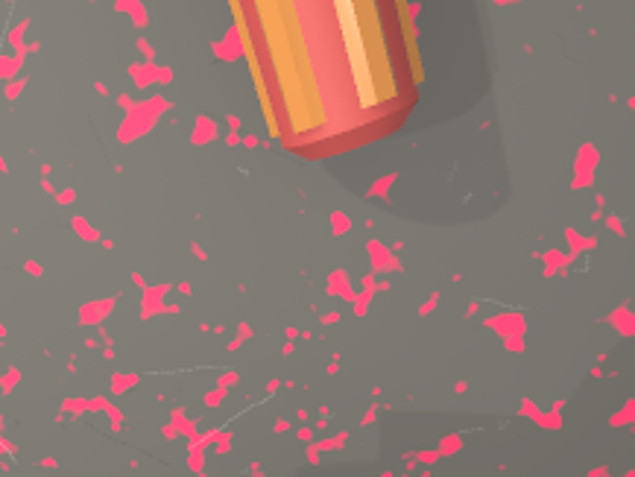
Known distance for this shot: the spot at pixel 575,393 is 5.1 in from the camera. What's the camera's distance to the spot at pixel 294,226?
4.6 in

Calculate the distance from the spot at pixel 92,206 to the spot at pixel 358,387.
2.4 in

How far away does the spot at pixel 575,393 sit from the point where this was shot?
5.1 in

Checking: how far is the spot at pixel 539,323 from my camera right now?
5 in

